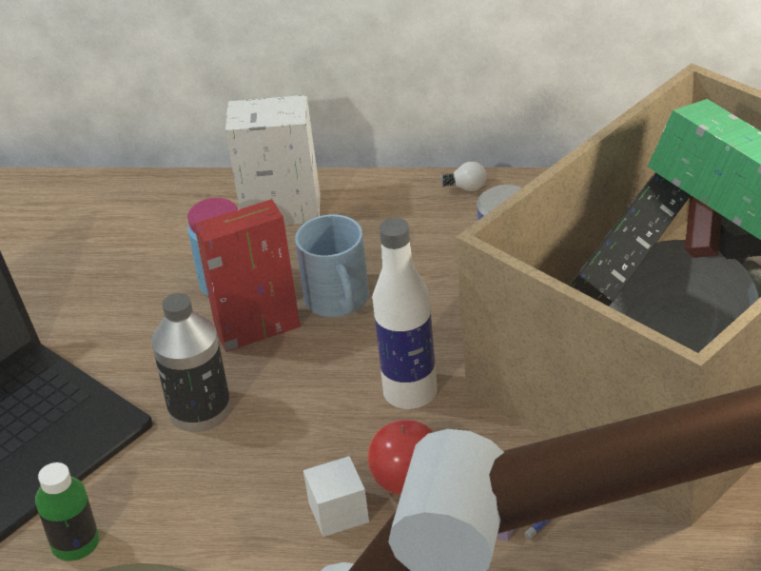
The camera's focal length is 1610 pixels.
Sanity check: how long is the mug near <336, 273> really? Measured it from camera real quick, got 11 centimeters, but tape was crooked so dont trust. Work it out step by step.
Distance from the camera ≈ 188.3 cm
Endpoints: (326, 215), (338, 316)
Size in the image = √((338 - 326)² + (316 - 215)²) = 102 px
Real size = distance from the camera · size in the image / focal length = 188.3 · 102 / 1610 = 11.9 cm
